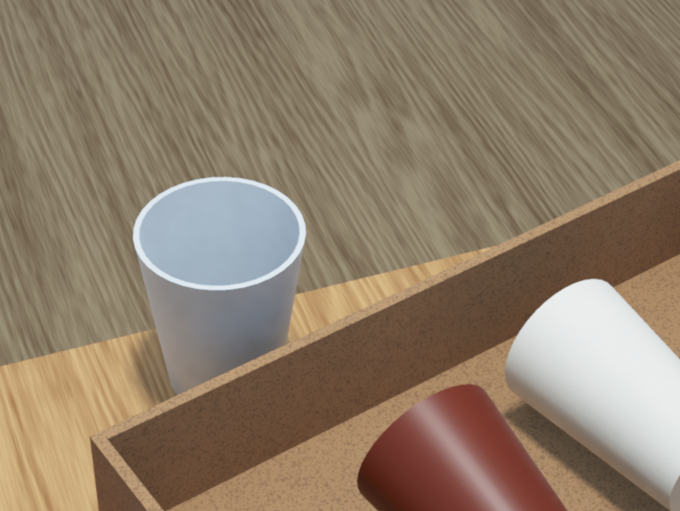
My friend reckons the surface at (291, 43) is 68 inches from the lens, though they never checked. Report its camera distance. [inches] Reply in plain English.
The range from the camera to the surface at (291, 43) is 100.2 inches.
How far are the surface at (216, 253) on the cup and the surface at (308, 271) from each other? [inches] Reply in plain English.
The segment joining the surface at (216, 253) on the cup and the surface at (308, 271) has a length of 48.3 inches.
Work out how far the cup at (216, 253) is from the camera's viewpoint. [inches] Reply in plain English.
The cup at (216, 253) is at a depth of 37 inches.
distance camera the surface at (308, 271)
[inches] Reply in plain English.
Seen from the camera, the surface at (308, 271) lies at a depth of 85.3 inches.
